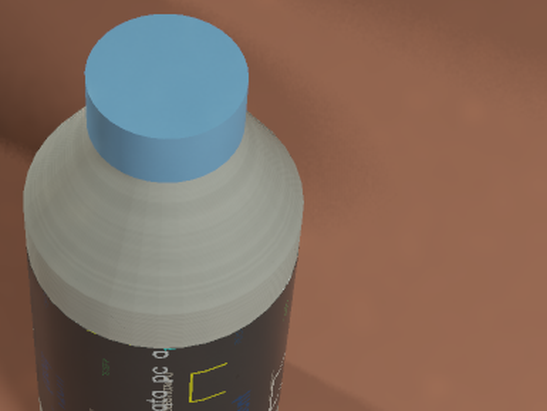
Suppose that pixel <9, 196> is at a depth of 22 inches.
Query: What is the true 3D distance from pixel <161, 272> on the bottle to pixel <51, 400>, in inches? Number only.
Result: 3.2
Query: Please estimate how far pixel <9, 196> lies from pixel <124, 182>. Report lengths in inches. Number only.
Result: 6.4
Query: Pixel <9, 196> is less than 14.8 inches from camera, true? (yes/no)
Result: No
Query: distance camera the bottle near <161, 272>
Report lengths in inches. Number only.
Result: 16.2
